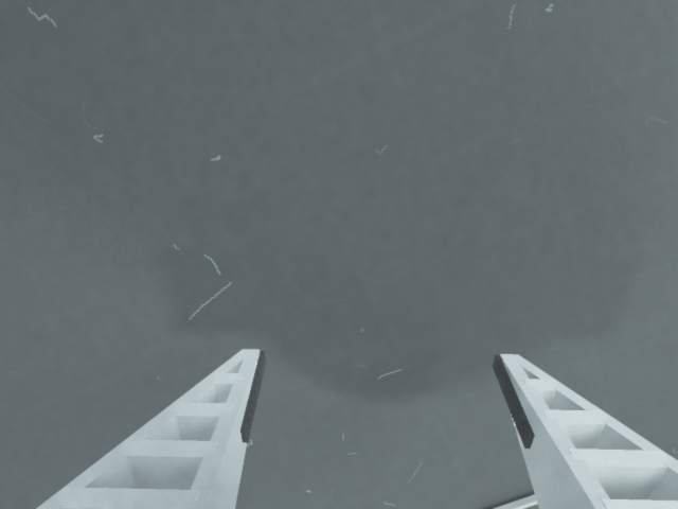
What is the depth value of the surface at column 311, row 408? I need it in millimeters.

157mm

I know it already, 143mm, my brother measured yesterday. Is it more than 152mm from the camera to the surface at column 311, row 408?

Nope

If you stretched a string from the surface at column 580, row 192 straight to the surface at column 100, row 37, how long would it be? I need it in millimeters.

110mm

